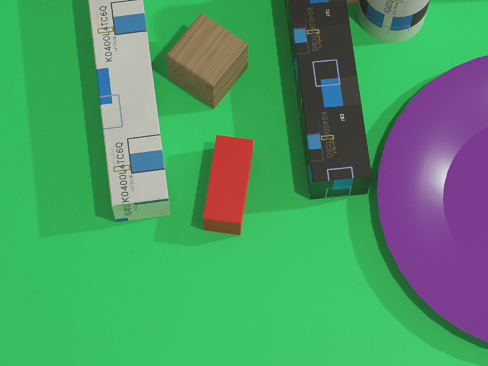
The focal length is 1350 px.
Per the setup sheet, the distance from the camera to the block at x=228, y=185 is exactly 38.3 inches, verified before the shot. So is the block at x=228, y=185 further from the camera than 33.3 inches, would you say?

yes

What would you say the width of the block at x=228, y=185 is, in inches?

1.1 inches

